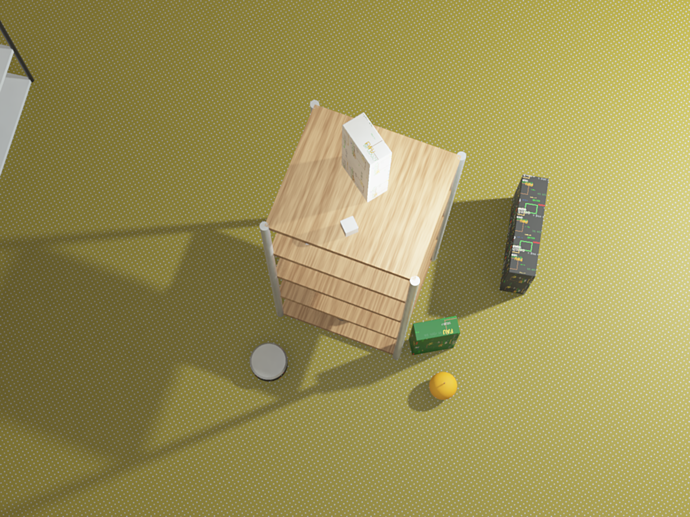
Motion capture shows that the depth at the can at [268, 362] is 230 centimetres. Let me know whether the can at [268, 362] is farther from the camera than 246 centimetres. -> No
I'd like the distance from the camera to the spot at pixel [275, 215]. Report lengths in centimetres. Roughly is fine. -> 182 centimetres
